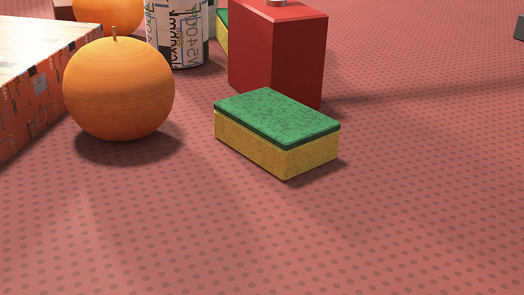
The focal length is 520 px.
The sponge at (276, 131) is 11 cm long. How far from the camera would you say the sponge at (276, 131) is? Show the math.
True span = 11.0 cm, as given
Edge pixels: (213, 103), (330, 160)
Apparent span = √((330 − 213)² + (160 − 103)²) = 130 px
Distance = focal length × true span ÷ apparent span = 520 × 11.0 ÷ 130 = 44.0 cm
